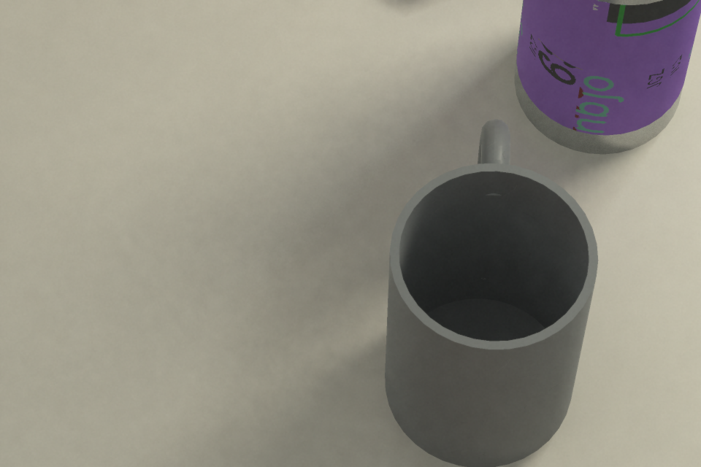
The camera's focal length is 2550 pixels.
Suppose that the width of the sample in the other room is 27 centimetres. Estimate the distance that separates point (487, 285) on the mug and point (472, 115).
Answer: Close to 8.1 centimetres.
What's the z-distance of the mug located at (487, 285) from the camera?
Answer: Estimated at 92.4 centimetres.
